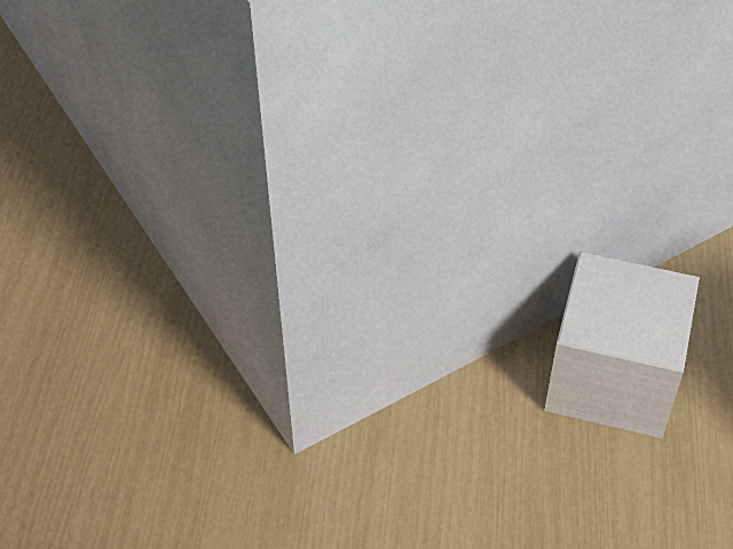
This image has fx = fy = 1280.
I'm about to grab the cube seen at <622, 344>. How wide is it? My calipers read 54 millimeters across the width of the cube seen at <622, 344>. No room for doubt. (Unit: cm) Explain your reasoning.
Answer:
True size = 5.4 cm (your figure)
There's nothing to calculate: the width is 5.4 cm.
